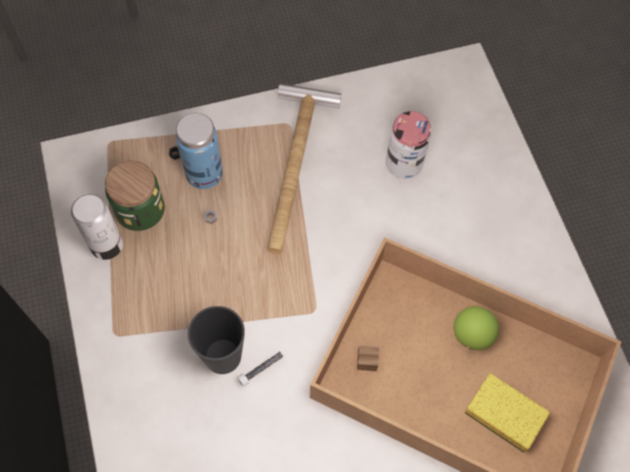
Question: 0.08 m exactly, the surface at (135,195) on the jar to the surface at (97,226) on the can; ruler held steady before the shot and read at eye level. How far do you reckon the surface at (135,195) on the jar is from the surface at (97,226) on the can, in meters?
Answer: 0.08 m

